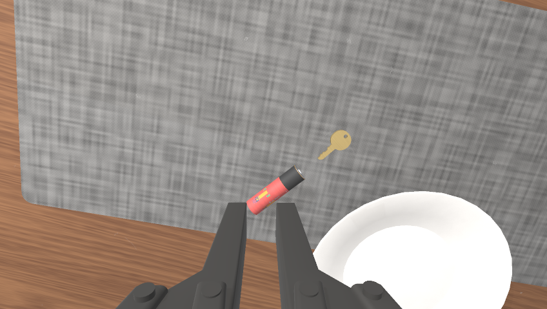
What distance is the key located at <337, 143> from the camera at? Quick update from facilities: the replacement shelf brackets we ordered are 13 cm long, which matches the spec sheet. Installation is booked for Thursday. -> 28.3 cm
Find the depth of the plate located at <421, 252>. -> 31.5 cm
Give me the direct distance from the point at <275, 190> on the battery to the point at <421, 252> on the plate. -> 18.9 cm
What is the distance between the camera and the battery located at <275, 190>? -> 27.9 cm
